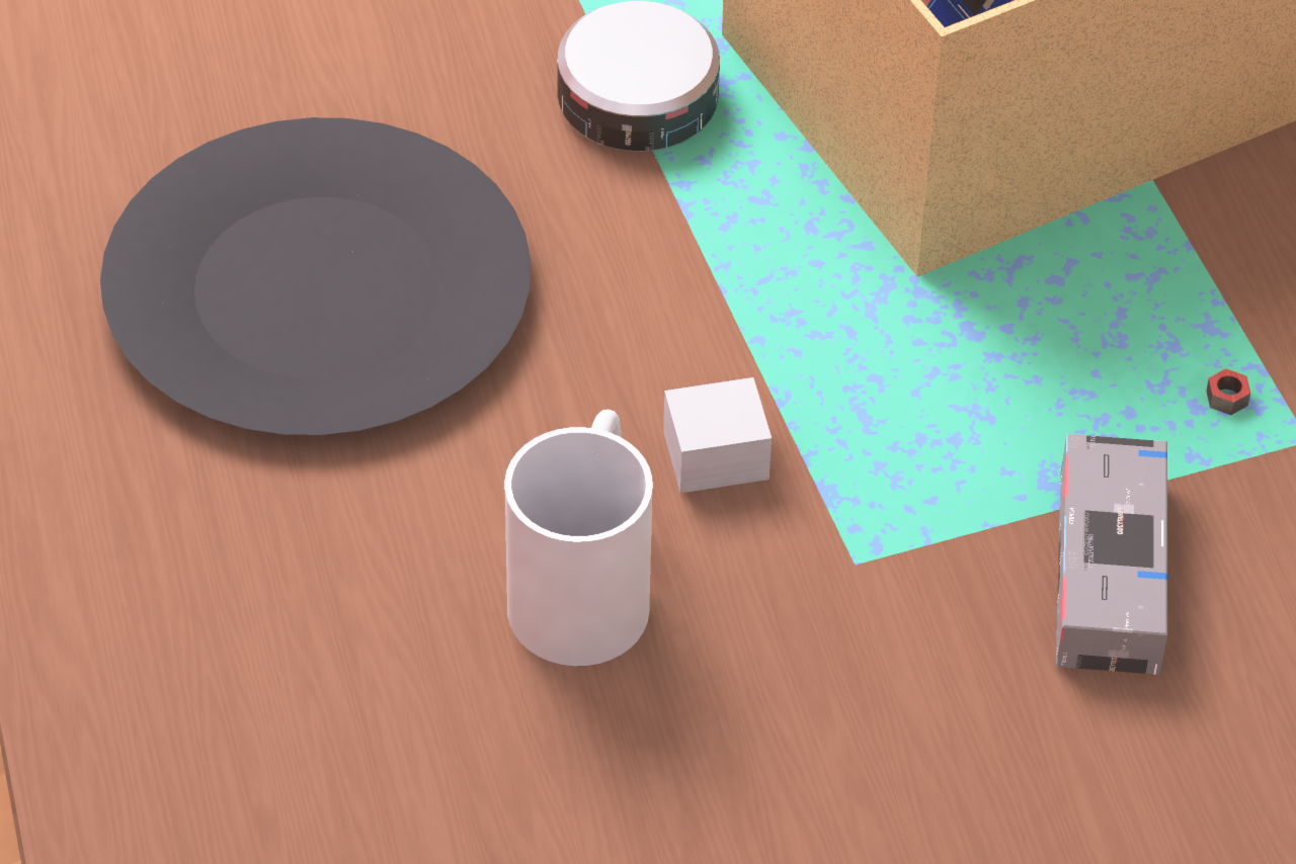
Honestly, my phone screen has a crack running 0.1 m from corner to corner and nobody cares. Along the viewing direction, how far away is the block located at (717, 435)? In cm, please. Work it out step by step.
Actual span ≈ 5.0 cm
Endpoints: (666, 442), (768, 427)
Apparent span = √((768 - 666)² + (442 - 427)²) = 103 px
Focal length ≈ 3920 px
Distance = focal length × actual span / apparent span = 3920 × 5.0 / 103 = 190.3 cm
